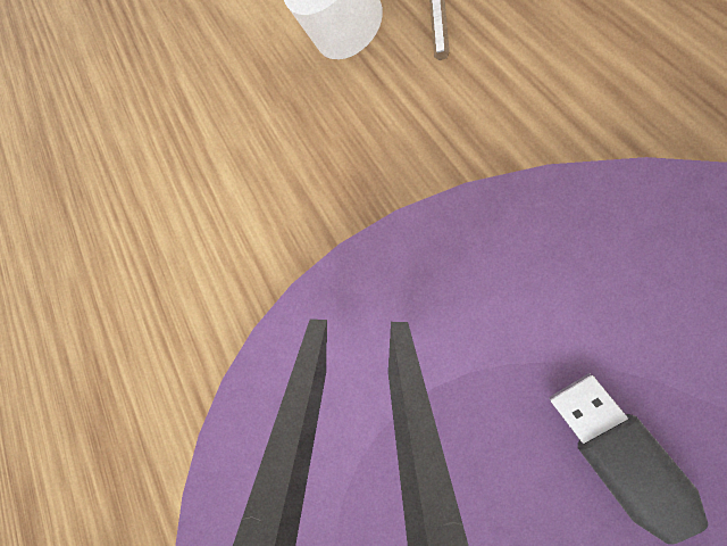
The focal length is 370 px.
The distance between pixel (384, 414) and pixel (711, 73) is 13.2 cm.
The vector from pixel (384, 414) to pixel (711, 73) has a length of 13.2 cm.
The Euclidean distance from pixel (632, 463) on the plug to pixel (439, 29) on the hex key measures 13.9 cm.
